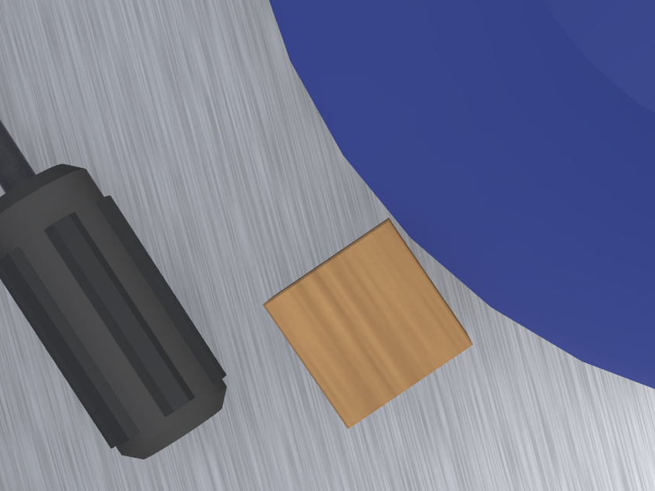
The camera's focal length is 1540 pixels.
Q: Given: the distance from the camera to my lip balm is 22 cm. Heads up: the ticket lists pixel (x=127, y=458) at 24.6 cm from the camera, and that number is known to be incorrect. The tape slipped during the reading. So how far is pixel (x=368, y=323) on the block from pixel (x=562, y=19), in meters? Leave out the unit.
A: 0.074
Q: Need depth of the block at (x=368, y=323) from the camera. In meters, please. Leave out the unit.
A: 0.284
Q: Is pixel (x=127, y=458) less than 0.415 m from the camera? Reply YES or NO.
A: YES
